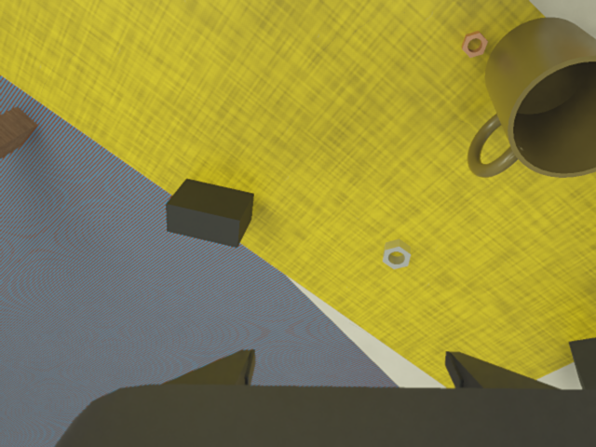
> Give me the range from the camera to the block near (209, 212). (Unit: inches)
17.3
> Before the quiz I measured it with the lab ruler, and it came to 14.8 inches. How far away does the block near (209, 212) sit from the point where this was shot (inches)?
14.8
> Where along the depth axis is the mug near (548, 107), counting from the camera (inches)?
12.5
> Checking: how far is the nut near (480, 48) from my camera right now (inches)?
11.9
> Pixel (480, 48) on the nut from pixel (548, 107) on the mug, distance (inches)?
2.5
